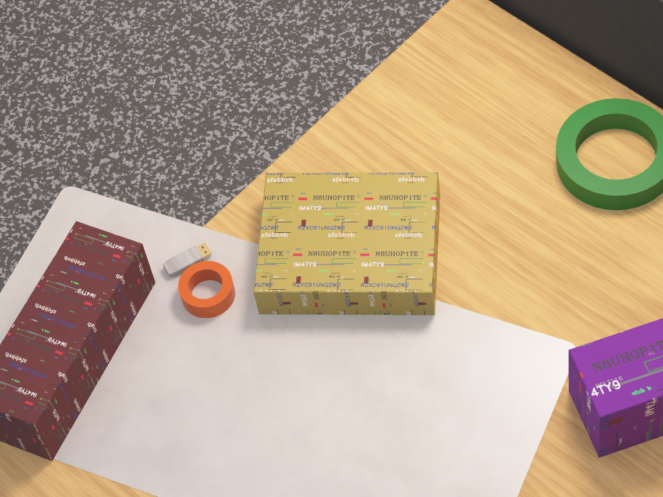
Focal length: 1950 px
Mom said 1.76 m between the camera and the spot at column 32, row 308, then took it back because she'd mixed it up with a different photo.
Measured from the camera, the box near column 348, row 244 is 1.77 m away.
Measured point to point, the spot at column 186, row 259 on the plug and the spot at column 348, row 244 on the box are 0.16 m apart.
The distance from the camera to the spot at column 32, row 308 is 1.73 m.
